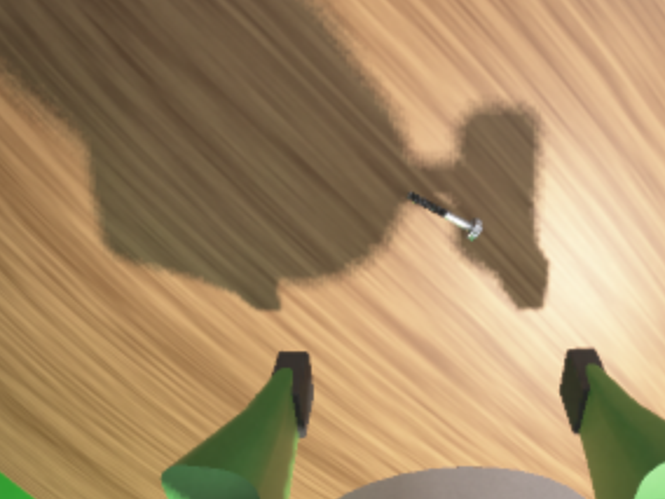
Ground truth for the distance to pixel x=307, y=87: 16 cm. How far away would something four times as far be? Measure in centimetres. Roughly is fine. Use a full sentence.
That would be 64 cm.

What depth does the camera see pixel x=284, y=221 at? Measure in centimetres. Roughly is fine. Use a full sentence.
The distance from the camera to pixel x=284, y=221 is 18 cm.

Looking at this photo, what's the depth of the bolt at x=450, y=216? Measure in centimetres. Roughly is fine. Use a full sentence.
Measured from the camera, the bolt at x=450, y=216 is 17 cm away.

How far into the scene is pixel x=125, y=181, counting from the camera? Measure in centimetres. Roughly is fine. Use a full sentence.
The depth of pixel x=125, y=181 is 18 cm.

